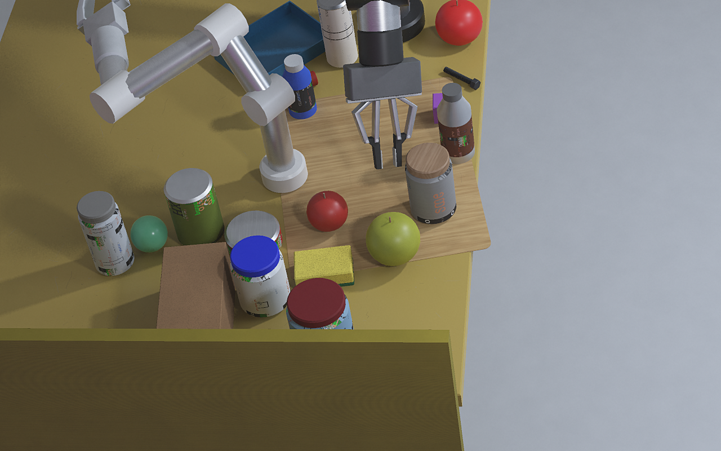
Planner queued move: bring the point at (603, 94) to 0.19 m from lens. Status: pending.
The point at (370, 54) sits 2.37 m from the camera.
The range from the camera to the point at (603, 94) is 3.56 m.
